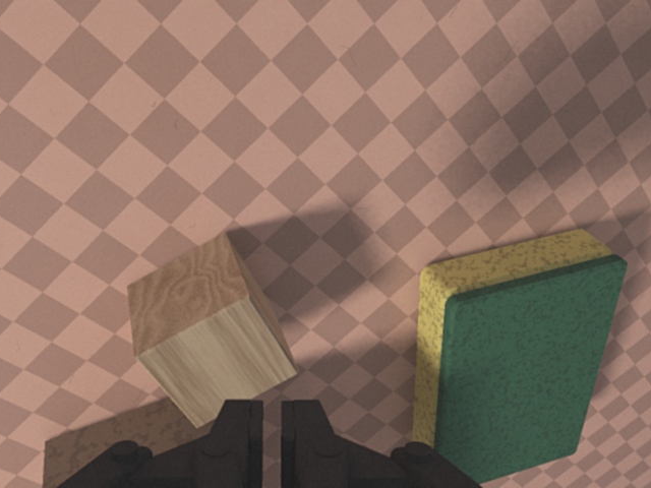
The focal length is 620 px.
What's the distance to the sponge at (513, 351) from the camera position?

0.219 meters

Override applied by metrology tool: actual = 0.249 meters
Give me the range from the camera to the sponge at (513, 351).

0.249 meters

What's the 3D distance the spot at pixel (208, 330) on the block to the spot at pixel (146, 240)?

0.042 meters

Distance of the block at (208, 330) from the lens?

0.181 meters

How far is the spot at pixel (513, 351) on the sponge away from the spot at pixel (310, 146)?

0.117 meters

